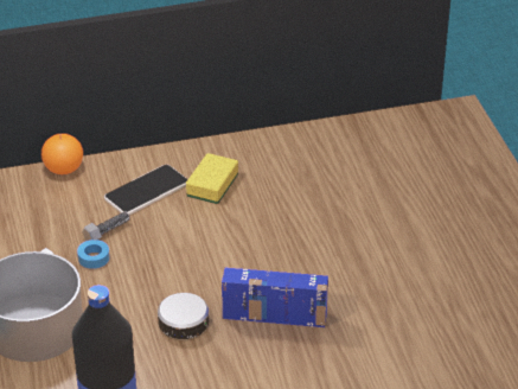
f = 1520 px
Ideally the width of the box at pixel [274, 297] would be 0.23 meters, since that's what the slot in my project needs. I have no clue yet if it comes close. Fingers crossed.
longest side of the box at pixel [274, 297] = 0.17 meters.
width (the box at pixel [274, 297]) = 0.09 meters.
